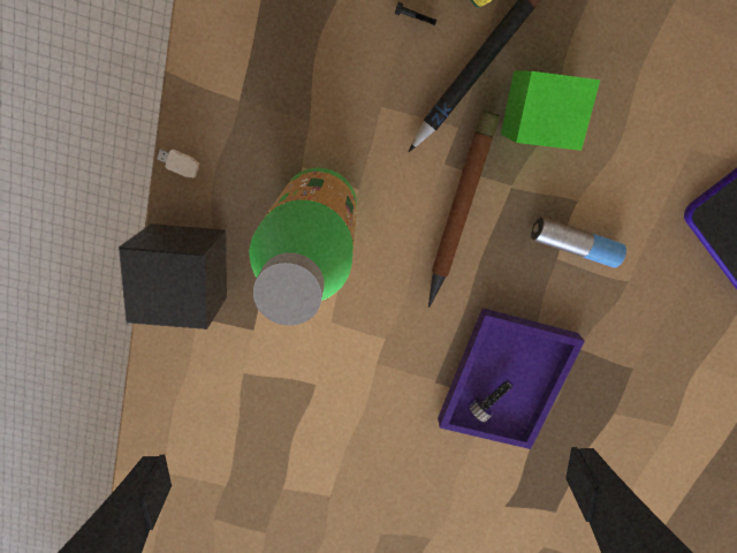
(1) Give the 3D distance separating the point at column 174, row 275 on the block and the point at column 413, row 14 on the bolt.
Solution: 0.223m
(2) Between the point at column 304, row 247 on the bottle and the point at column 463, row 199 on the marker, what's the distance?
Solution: 0.155m
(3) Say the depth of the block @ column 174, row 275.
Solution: 0.333m
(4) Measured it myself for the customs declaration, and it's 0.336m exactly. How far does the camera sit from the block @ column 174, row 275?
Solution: 0.336m
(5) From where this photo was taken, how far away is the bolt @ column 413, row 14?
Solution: 0.323m
